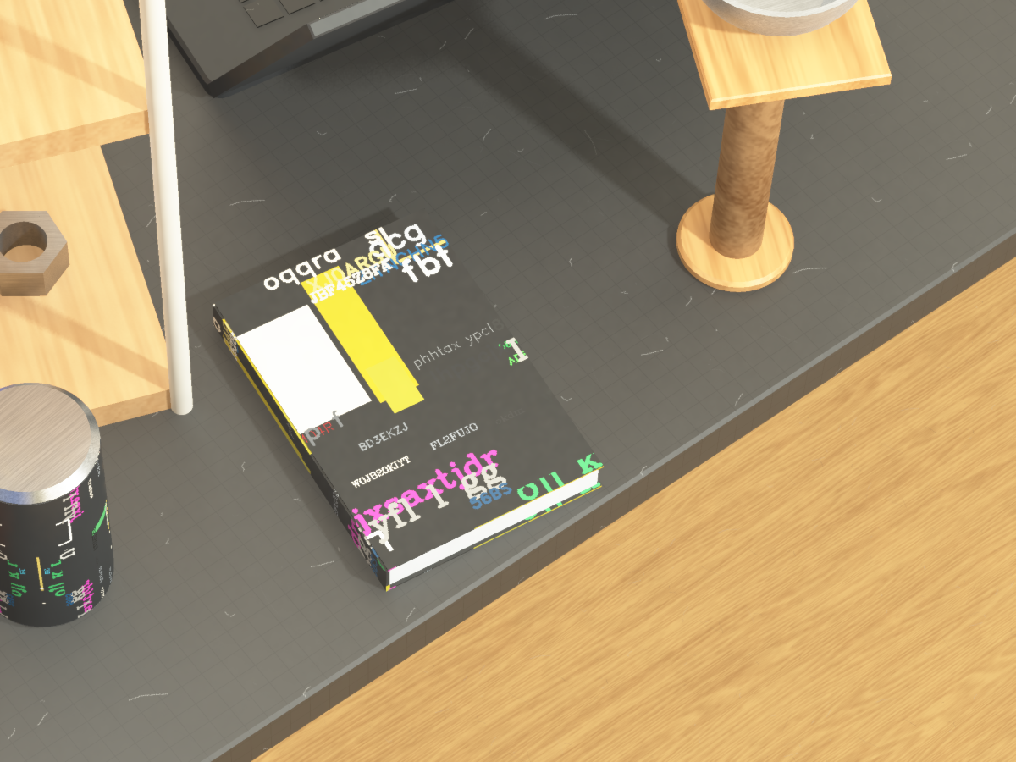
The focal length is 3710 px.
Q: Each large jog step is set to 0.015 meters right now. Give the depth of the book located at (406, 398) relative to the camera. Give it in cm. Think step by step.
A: Real span ≈ 12.5 cm
Endpoints: (303, 462), (508, 329)
Span in pixels = √((508 - 303)² + (462 - 329)²) = 244 px
Distance = focal length × real span / span in pixels = 3710 × 12.5 / 244 = 190.1 cm
